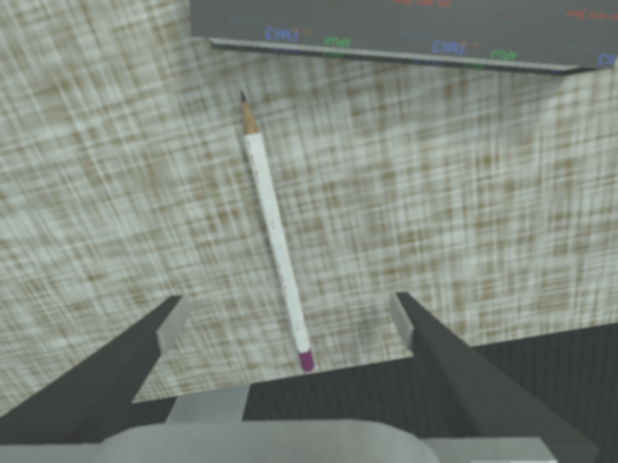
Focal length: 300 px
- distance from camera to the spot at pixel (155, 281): 152 mm.
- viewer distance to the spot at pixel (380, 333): 161 mm.
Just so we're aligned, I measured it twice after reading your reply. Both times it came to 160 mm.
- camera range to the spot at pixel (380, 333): 160 mm.
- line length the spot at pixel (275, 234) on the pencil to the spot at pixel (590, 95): 138 mm.
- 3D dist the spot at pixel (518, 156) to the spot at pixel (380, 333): 105 mm.
